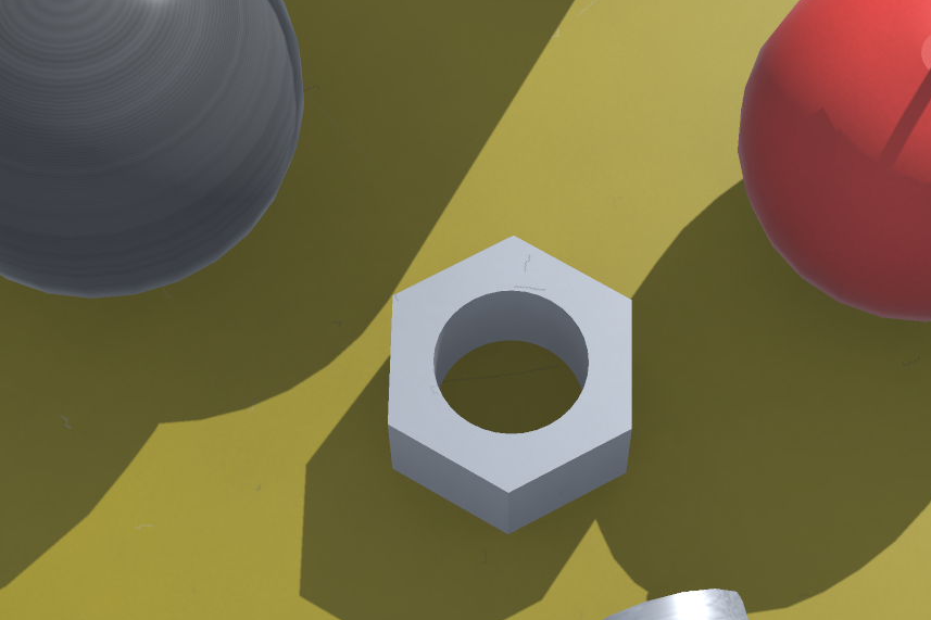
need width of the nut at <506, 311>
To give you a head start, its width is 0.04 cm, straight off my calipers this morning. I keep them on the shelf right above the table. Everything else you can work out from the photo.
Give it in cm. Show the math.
0.04 cm can't be right, so I'll go by the picture.
Depth ≈ 41.6 cm
Endpoints: (389, 384), (631, 384)
Apparent size = 631 - 389 = 242 px
Focal length ≈ 2620 px
Real size = depth · apparent size / focal length = 41.6 · 242 / 2620 = 3.8 cm
